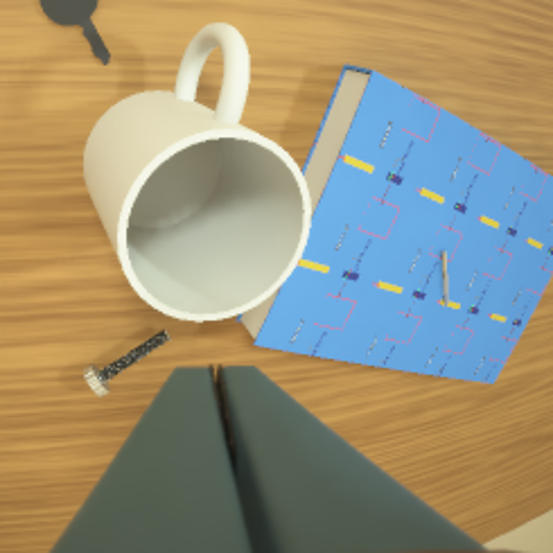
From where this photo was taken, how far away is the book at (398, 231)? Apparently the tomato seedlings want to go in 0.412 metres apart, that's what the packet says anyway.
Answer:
Measured from the camera, the book at (398, 231) is 0.335 metres away.
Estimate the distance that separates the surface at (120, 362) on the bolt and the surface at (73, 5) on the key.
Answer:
The 3D distance between the surface at (120, 362) on the bolt and the surface at (73, 5) on the key comes to 0.192 metres.
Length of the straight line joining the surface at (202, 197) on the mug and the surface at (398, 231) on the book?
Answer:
From the surface at (202, 197) on the mug to the surface at (398, 231) on the book it is 0.117 metres.
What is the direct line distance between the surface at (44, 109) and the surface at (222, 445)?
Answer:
The surface at (44, 109) and the surface at (222, 445) are 0.227 metres apart.
